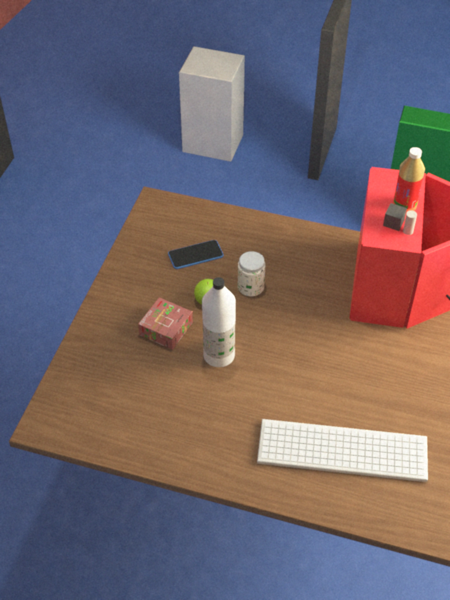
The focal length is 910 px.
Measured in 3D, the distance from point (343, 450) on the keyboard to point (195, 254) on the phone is 0.81 m.
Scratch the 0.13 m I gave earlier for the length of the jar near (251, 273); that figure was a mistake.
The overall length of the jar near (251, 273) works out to 0.14 m.
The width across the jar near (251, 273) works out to 0.08 m.
